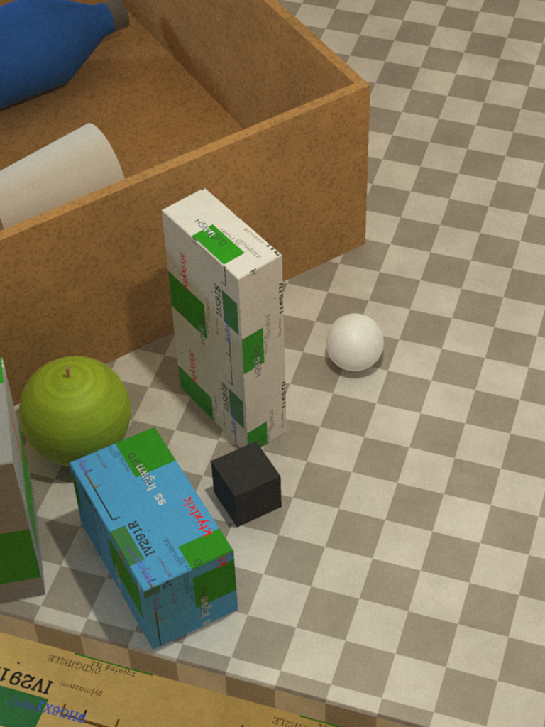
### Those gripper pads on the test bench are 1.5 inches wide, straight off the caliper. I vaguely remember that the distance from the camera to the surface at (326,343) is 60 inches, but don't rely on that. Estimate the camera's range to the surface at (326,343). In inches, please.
About 46 inches

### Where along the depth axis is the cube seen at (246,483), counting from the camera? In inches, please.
About 42 inches

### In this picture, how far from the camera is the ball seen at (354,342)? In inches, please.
About 46 inches

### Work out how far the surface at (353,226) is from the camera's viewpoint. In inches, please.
About 50 inches

